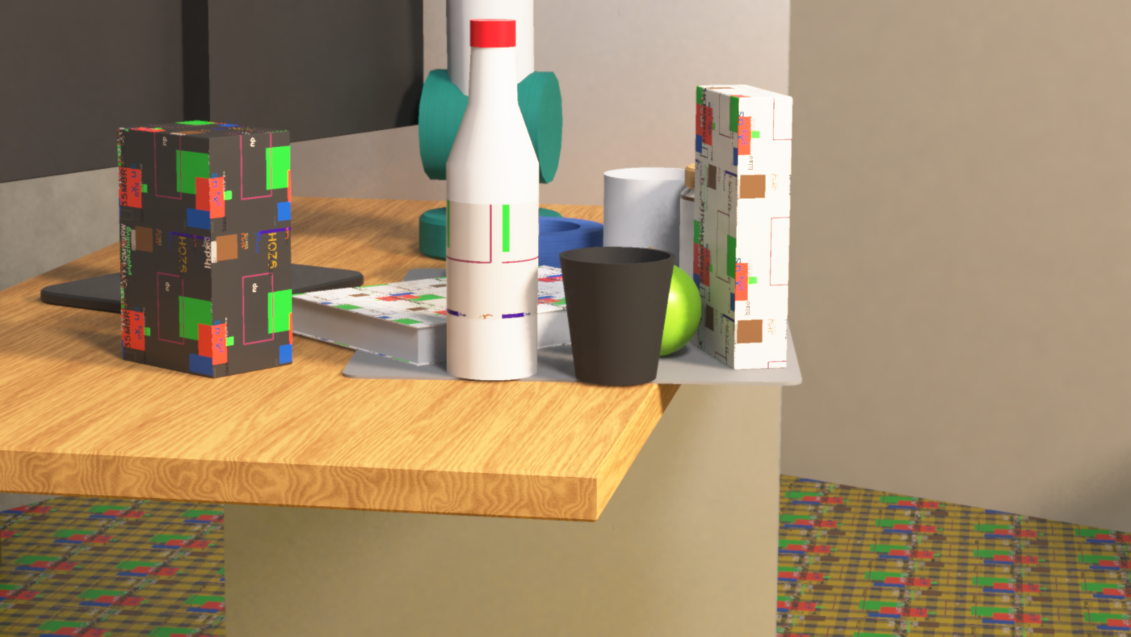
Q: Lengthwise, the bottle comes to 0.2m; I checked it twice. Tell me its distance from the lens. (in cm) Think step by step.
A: Actual span ≈ 20.0 cm (from the question)
Opposite edges: (492, 18), (492, 379)
Span in pixels = 379 − 18 = 361 px
Focal length ≈ 2560 px
Distance from the camera = focal length × actual span / span in pixels = 2560 × 20.0 / 361 = 141.8 cm
